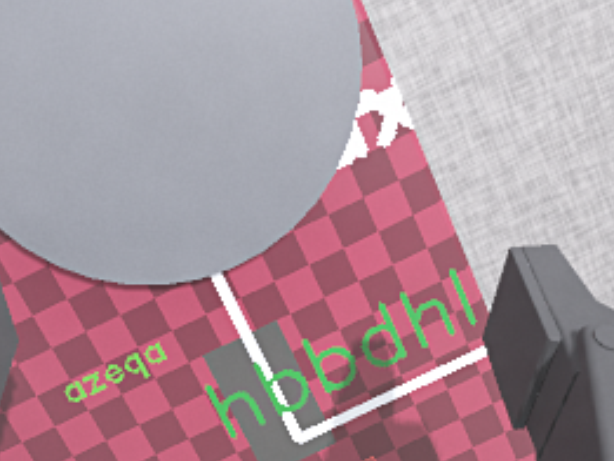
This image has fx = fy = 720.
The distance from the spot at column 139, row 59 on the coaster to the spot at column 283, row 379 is 8.8 cm.
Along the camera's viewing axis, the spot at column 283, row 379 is 18.8 cm out.
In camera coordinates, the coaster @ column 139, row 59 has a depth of 16.1 cm.
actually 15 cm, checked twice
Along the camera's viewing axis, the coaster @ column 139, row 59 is 15 cm out.
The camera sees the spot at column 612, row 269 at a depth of 116.3 cm.
